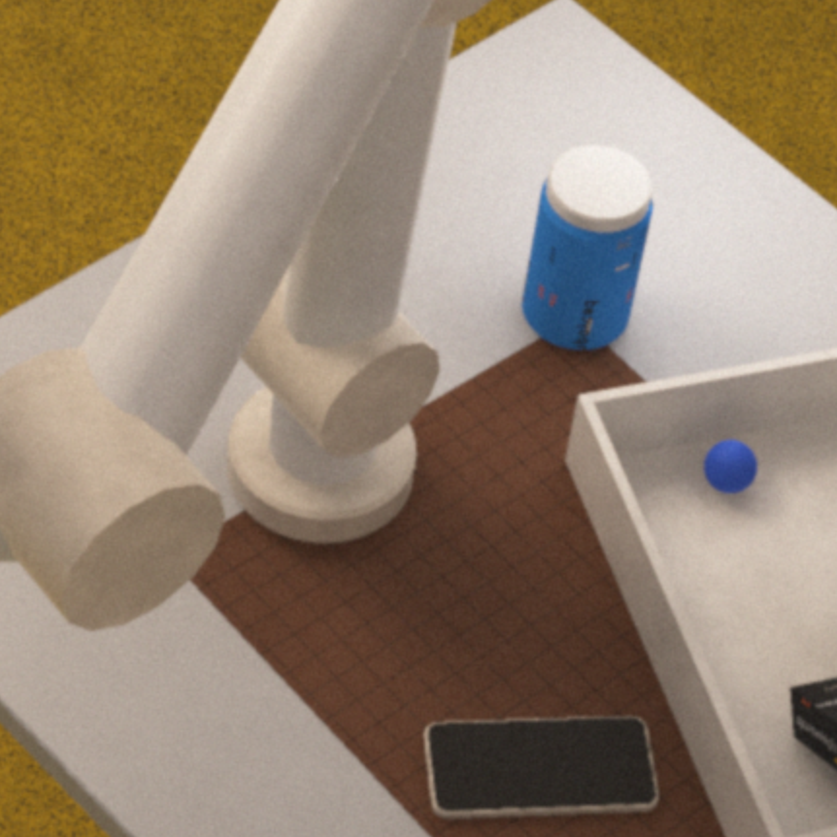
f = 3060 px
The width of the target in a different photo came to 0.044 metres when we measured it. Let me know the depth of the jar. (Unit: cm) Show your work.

Real span ≈ 8.3 cm
Edge pixels: (532, 238), (641, 257)
Span in pixels = √((641 - 532)² + (257 - 238)²) = 111 px
Distance from the camera = focal length · real span / span in pixels = 3060 · 8.3 / 111 = 228.8 cm
